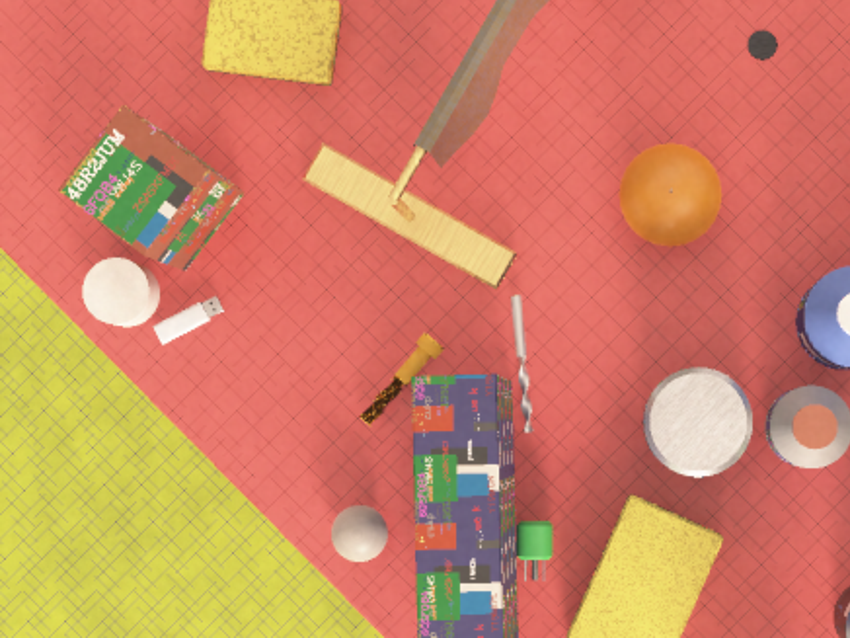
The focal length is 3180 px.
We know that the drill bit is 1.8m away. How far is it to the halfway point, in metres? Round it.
0.9m

